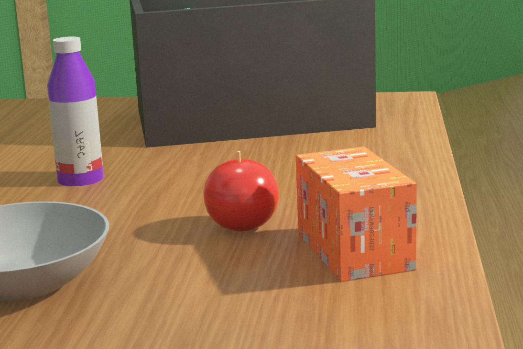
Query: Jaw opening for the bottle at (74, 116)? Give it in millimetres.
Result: Around 52 millimetres.
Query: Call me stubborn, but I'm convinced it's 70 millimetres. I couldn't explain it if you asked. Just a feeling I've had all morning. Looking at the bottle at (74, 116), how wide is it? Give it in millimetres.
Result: Around 52 millimetres.
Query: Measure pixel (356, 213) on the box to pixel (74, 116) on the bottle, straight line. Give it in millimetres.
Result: Around 398 millimetres.
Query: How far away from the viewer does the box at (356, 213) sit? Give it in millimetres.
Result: Around 798 millimetres.
